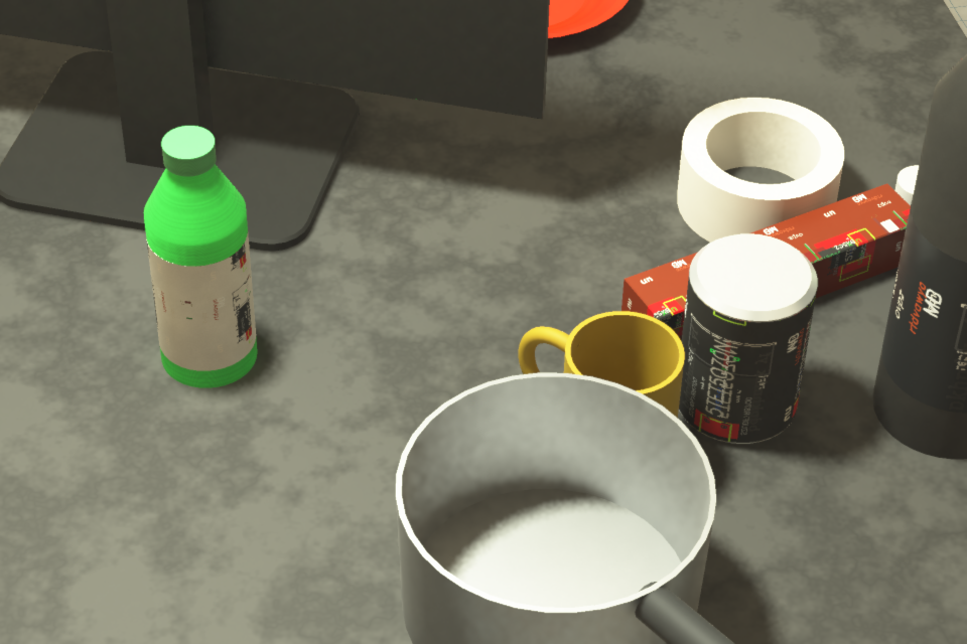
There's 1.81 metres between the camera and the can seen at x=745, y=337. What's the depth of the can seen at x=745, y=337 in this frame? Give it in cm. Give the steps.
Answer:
Distance from the camera ≈ 181.0 cm, as given
So the depth is 181.0 cm.
